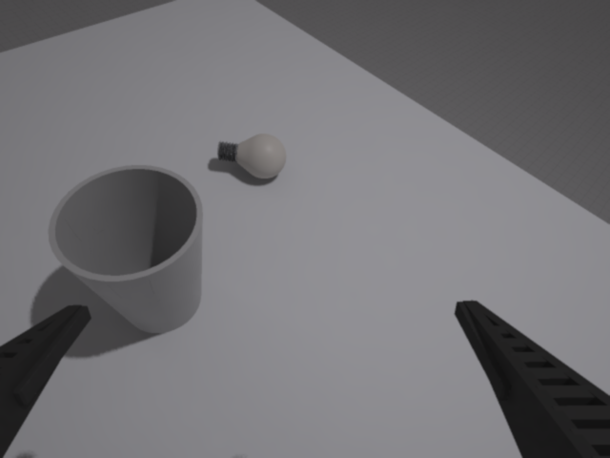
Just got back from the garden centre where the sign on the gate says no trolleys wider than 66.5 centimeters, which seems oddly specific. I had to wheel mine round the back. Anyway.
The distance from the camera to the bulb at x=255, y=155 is 32.2 centimeters.
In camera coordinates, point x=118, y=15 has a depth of 169.1 centimeters.
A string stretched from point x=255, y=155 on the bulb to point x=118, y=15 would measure 178.8 centimeters.
